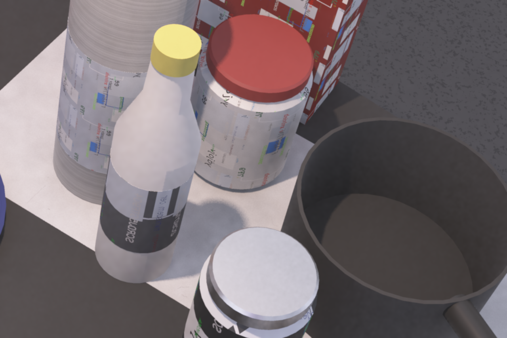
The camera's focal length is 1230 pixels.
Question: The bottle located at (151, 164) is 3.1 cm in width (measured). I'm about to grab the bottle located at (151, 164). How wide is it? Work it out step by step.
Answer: Physical size = 3.1 cm, as given
Answer: 3.1 cm
